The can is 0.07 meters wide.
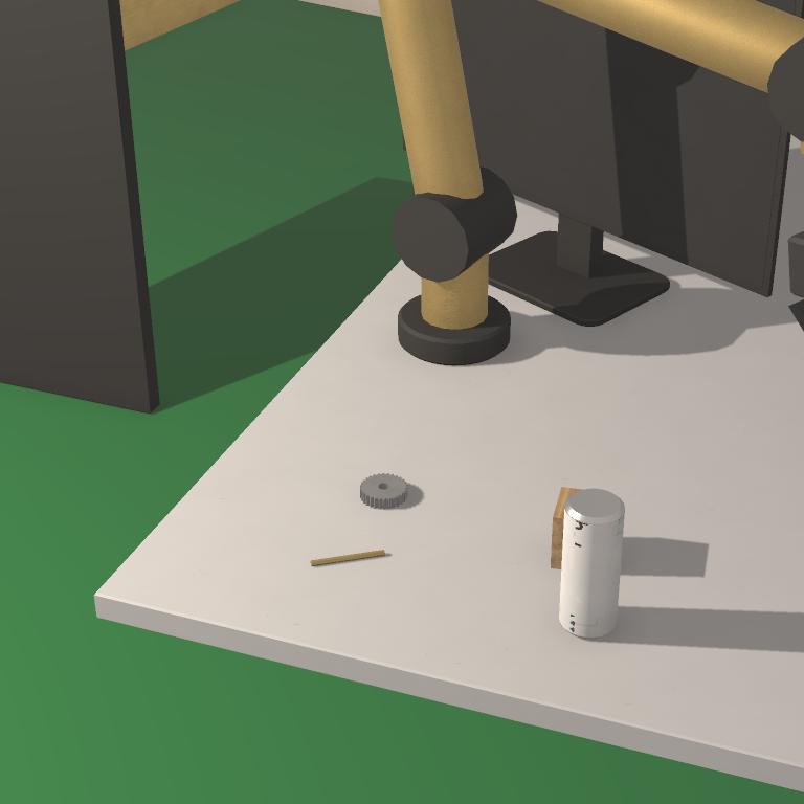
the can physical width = 0.07 meters
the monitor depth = 2.7 meters
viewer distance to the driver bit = 2.17 meters
